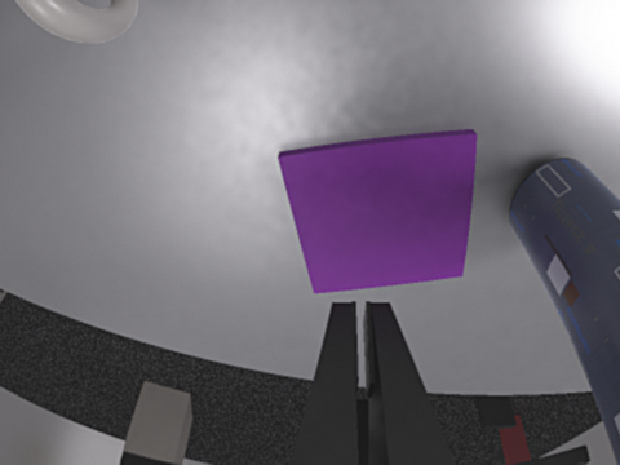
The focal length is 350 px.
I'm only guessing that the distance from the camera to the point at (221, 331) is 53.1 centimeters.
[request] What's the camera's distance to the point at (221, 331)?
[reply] 22.9 centimeters
